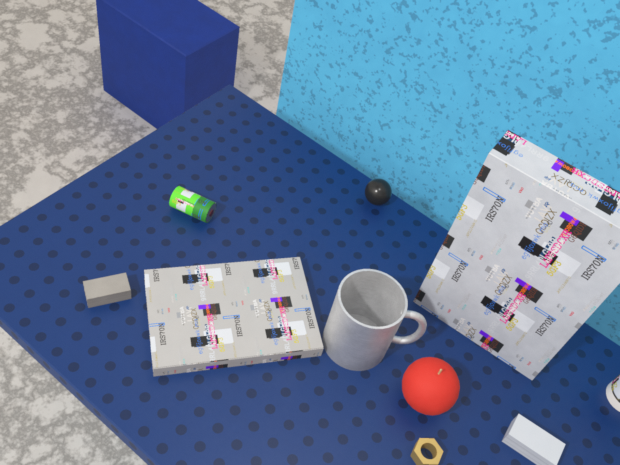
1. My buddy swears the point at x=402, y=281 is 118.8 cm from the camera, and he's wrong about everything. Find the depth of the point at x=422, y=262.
~103.1 cm
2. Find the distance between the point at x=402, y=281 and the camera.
~100.2 cm
